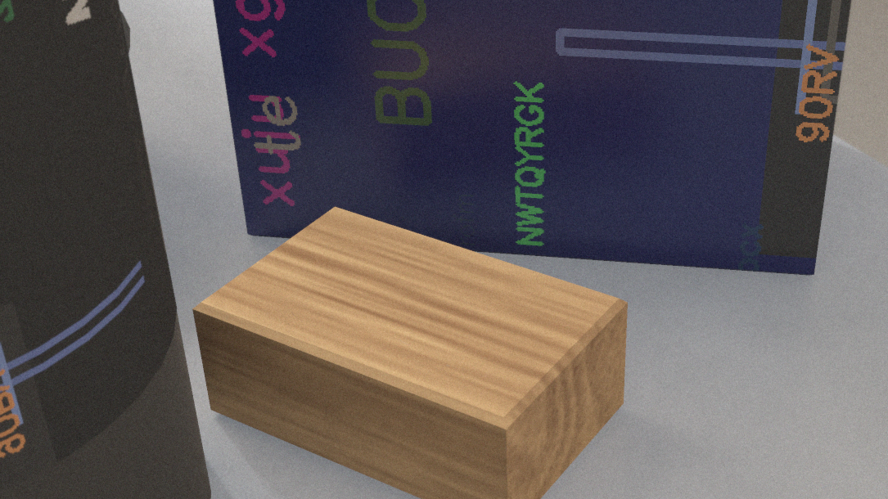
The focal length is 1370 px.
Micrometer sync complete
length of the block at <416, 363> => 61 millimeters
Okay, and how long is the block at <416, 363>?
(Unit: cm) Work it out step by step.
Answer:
Actual span ≈ 6.1 cm (from the question)
Answer: 6.1 cm
